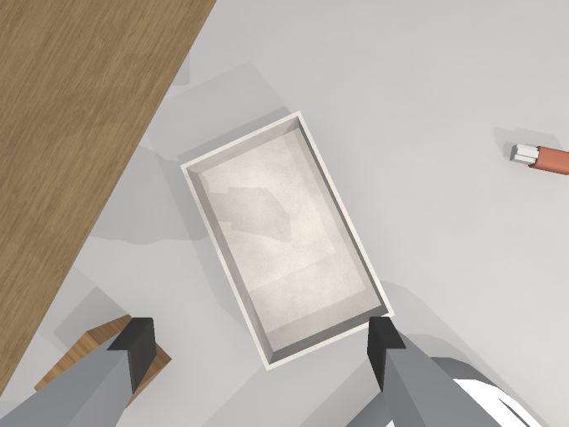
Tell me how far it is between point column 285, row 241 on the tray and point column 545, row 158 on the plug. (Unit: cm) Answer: About 20.1 cm.
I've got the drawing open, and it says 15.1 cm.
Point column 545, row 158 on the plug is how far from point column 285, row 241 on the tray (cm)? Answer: 15.1 cm.
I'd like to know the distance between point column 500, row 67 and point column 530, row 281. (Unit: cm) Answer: About 12.6 cm.
